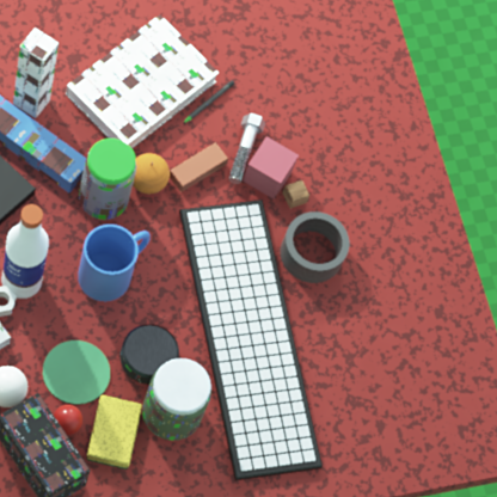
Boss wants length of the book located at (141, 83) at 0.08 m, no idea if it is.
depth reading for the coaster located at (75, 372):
2.95 m.
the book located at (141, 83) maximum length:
0.2 m.
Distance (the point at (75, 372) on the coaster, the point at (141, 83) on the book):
0.48 m.
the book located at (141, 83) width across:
0.14 m.
